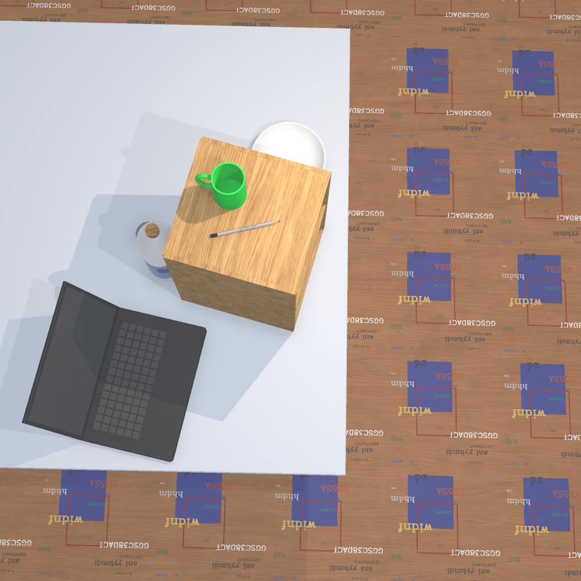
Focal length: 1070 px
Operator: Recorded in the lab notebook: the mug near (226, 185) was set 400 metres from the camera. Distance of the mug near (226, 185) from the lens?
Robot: Roughly 2.23 metres. The 400 metres figure must have the wrong number or unit.
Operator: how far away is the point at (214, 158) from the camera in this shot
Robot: It's about 2.25 metres away.
